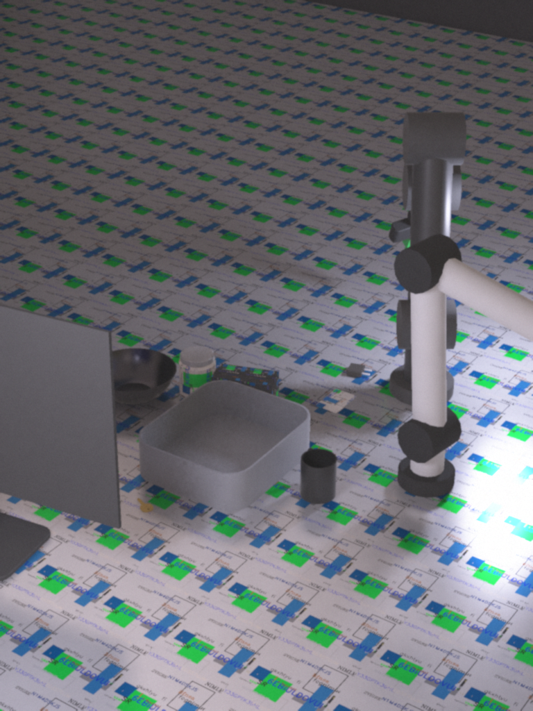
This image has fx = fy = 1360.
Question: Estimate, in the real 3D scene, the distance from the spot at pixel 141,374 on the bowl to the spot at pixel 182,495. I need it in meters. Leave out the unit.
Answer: 0.46

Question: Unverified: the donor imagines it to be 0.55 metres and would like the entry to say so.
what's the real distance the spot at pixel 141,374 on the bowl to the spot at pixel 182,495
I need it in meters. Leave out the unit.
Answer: 0.46

